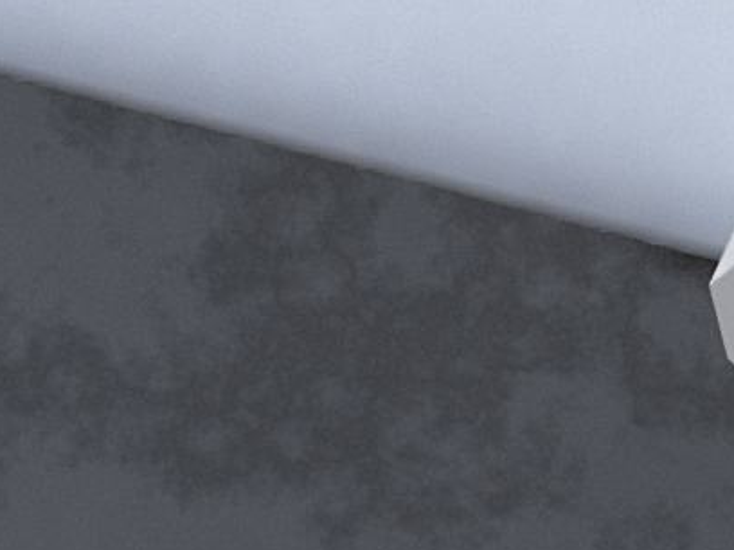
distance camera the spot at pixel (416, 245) Roughly 63.8cm.
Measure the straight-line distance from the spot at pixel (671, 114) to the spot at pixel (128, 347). About 31.3cm.
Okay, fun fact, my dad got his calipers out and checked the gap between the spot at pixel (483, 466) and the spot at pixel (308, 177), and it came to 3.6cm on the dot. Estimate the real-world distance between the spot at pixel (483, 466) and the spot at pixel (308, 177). According to the information above, 3.6cm.
